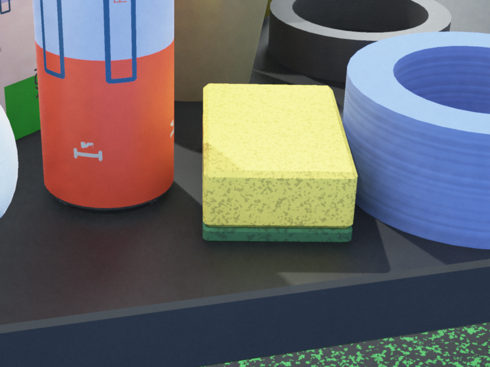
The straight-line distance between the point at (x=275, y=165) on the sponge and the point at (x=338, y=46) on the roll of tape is 6.5 in.
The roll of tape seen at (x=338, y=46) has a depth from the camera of 20.9 in.
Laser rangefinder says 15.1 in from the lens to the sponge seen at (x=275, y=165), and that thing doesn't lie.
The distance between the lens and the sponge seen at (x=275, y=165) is 15.1 in.
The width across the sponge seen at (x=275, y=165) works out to 2.2 in.
